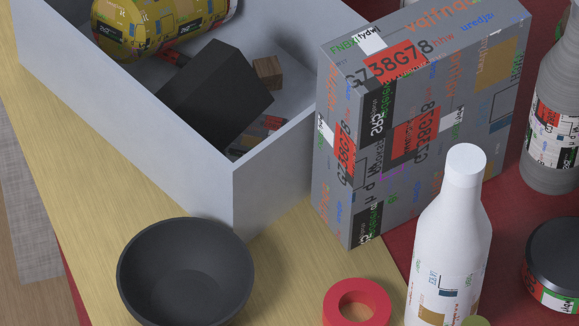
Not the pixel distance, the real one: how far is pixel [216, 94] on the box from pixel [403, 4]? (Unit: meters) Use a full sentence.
The 3D distance between pixel [216, 94] on the box and pixel [403, 4] comes to 0.23 meters.
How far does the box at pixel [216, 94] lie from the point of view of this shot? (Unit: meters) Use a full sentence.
The box at pixel [216, 94] is at a depth of 1.51 meters.
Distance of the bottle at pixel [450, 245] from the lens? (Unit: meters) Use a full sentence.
Along the camera's viewing axis, the bottle at pixel [450, 245] is 1.35 meters out.
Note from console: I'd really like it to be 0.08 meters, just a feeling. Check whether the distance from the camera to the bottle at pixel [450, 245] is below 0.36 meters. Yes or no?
no
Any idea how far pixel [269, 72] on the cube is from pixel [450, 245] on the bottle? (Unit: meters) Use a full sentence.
The straight-line distance between pixel [269, 72] on the cube and pixel [450, 245] on the bottle is 0.34 meters.
